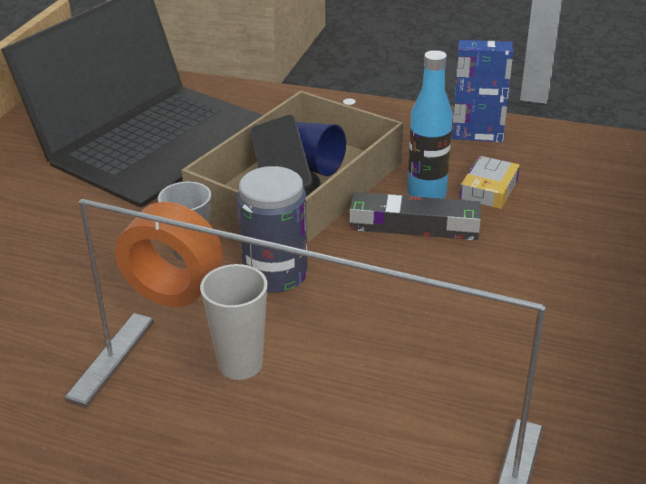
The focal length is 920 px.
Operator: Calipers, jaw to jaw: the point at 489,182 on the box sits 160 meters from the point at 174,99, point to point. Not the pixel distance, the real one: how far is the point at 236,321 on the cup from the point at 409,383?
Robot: About 0.283 meters
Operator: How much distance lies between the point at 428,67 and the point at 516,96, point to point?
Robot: About 1.93 meters
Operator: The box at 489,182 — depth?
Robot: About 1.406 meters
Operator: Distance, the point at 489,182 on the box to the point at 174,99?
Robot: It looks closer to 0.608 meters, so I'd double-check that 160 meters.
